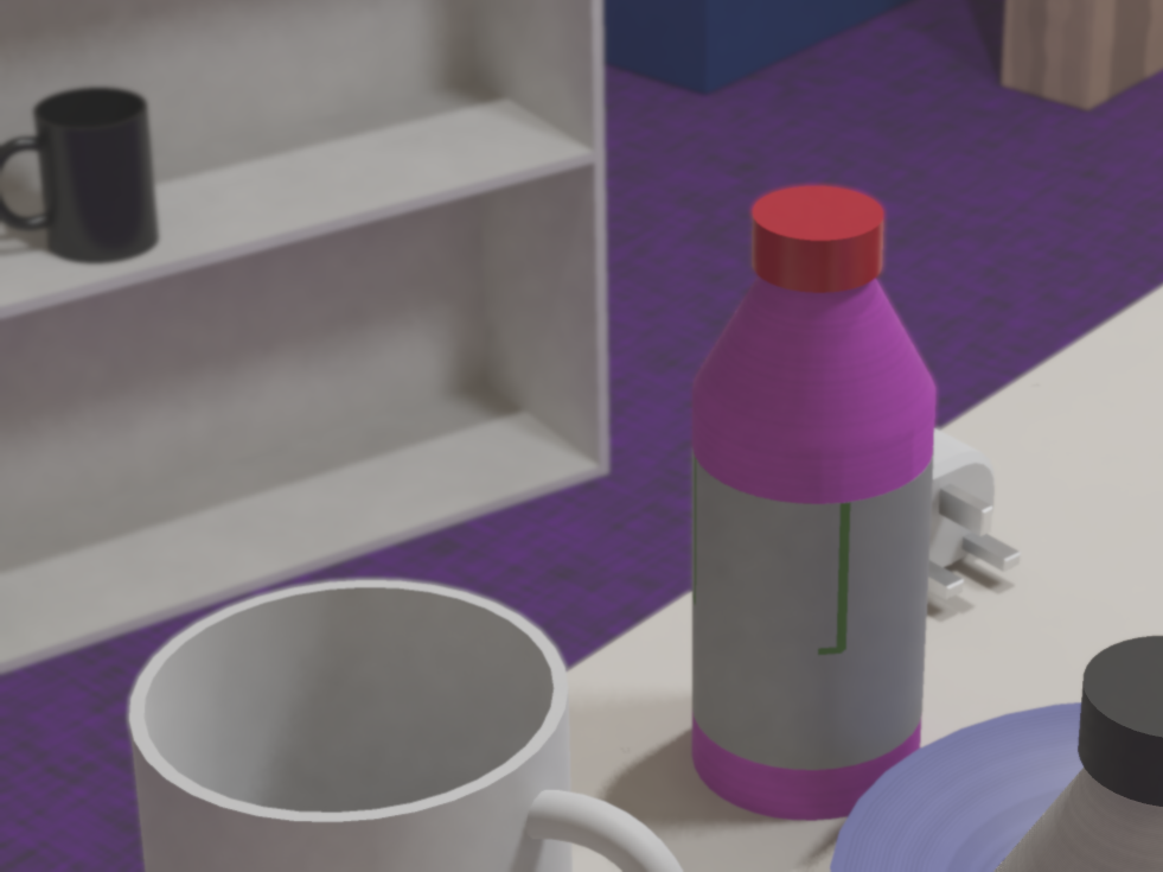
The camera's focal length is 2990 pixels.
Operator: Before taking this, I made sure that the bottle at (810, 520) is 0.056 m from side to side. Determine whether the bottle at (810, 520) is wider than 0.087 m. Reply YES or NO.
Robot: NO
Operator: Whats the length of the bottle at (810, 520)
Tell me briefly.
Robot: The overall length of the bottle at (810, 520) works out to 0.154 m.
